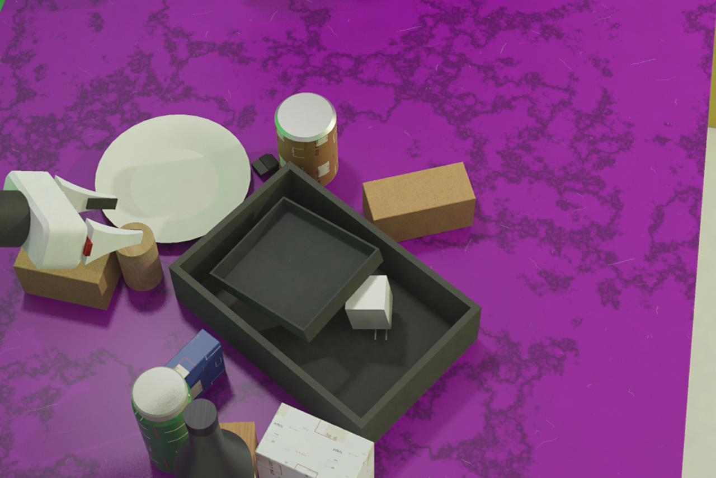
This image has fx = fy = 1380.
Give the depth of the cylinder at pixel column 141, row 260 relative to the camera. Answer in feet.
5.2

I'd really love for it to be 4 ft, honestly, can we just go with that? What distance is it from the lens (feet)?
5.2

